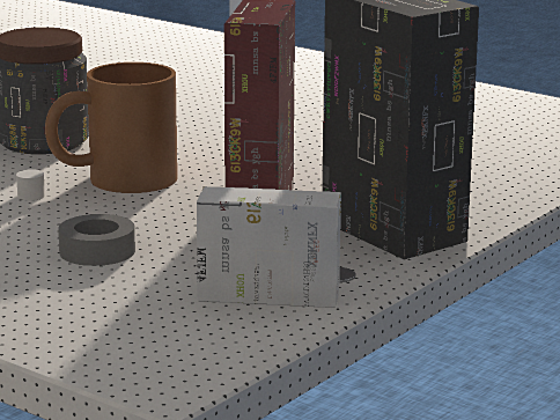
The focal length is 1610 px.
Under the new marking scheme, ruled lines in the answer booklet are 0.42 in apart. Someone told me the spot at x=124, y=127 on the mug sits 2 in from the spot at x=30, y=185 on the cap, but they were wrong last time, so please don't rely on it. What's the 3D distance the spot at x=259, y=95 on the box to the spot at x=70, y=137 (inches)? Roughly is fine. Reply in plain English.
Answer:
My estimate is 10 in.
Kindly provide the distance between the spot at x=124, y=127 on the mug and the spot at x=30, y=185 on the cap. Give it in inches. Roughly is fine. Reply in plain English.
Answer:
approx 3 in
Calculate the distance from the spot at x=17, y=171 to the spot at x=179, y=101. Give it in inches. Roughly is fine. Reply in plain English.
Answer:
Roughly 10 in.
